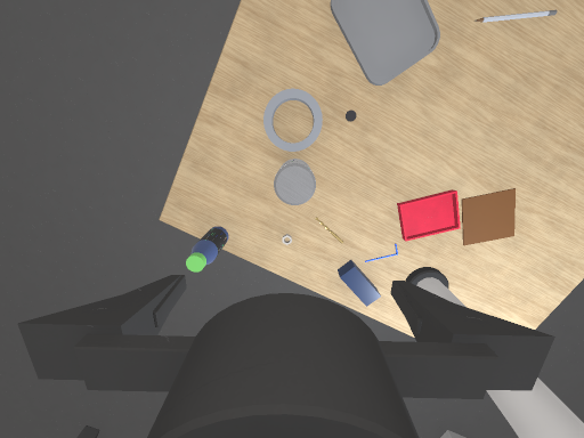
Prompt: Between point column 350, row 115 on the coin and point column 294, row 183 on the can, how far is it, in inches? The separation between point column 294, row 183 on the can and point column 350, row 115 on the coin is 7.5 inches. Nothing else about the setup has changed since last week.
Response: 7.5 inches

